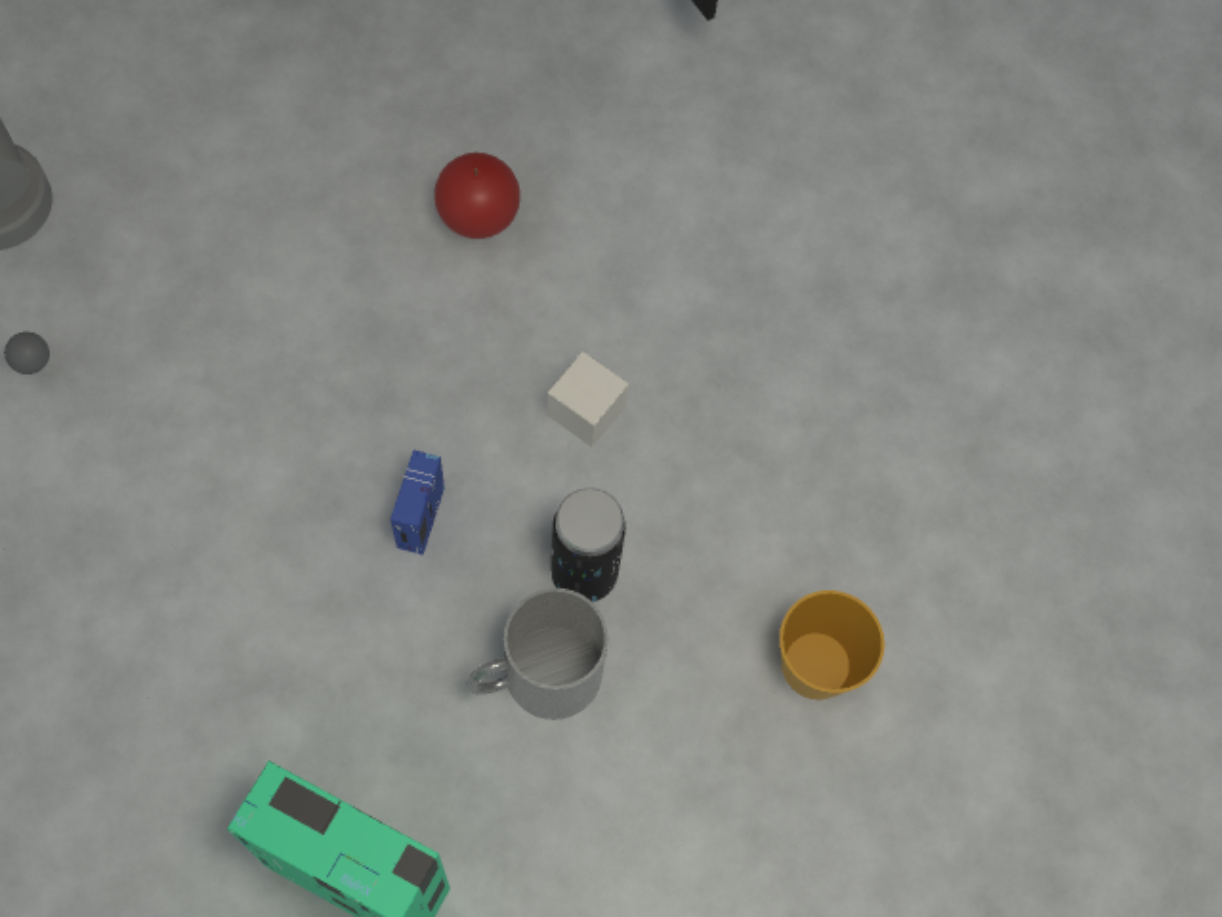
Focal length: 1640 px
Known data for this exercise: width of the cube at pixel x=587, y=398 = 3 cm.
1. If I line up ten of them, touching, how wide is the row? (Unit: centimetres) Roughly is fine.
It works out to 30 cm.
